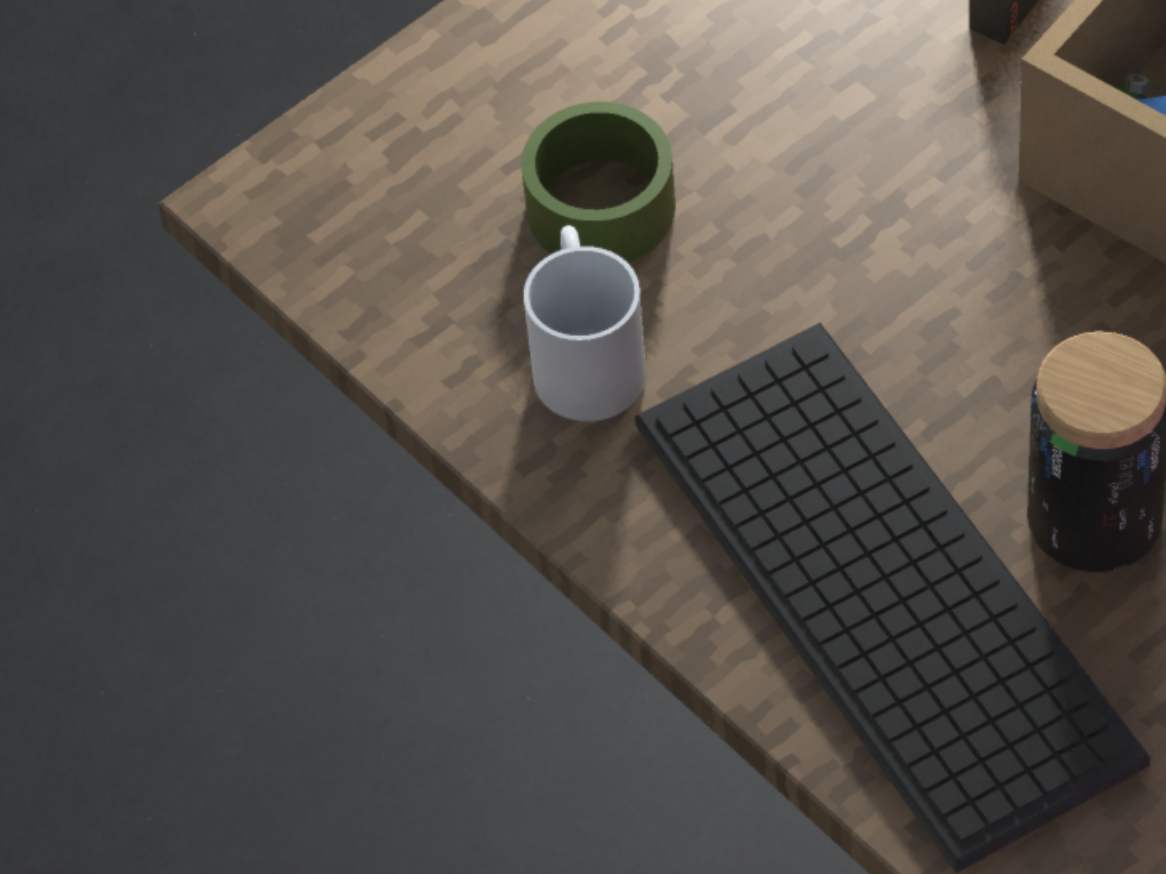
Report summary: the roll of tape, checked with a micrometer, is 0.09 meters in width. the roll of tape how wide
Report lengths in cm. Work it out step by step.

Actual size: about 9.0 cm (as stated)
Answer: 9.0 cm
